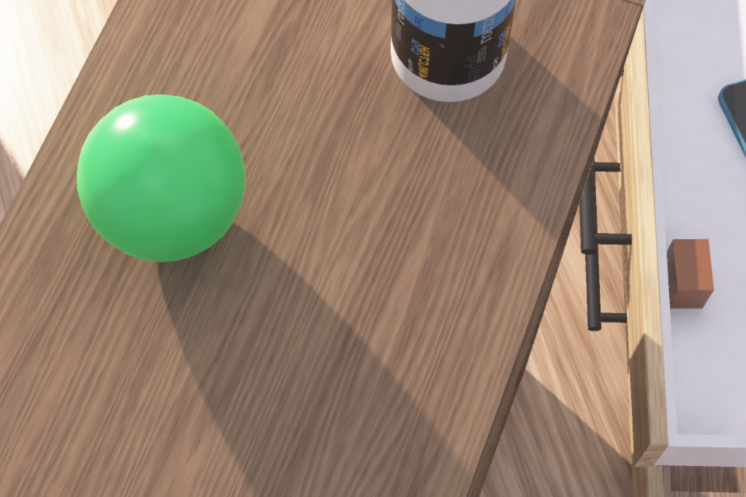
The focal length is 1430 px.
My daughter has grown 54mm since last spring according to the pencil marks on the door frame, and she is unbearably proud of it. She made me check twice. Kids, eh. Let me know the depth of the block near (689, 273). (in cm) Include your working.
Real span ≈ 2.9 cm
Edge pixels: (668, 274), (712, 272)
Span in pixels = √((712 − 668)² + (274 − 272)²) = 44 px
Distance from the camera = focal length × real span ÷ span in pixels = 1430 × 2.9 ÷ 44 = 94.2 cm
